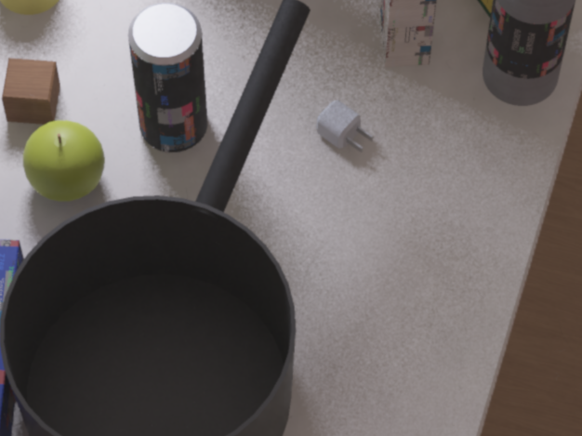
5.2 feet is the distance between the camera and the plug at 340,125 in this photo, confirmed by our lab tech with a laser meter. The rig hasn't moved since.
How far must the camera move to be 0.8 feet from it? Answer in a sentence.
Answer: It works out to 4.4 feet.
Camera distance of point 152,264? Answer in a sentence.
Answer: Along the camera's viewing axis, point 152,264 is 5 feet out.
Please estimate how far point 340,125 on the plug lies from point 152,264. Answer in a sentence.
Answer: The segment joining point 340,125 on the plug and point 152,264 has a length of 0.6 feet.
